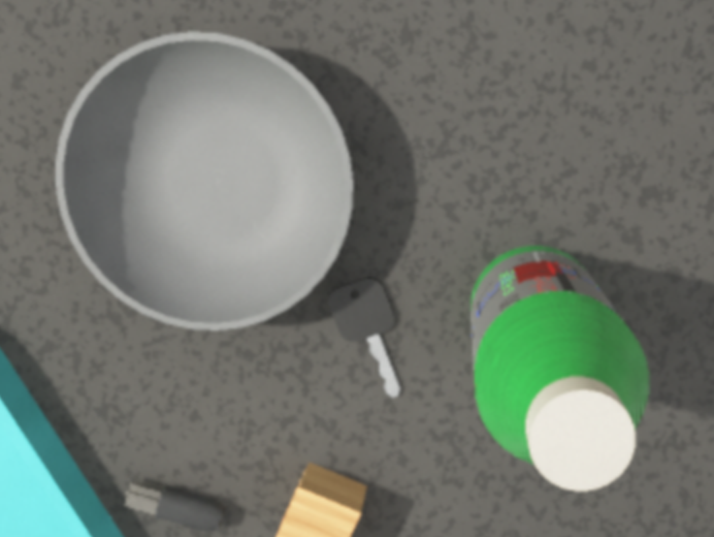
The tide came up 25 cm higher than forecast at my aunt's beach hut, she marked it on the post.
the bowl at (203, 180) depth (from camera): 42 cm.
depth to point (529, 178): 41 cm.
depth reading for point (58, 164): 40 cm.
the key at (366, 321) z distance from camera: 43 cm.
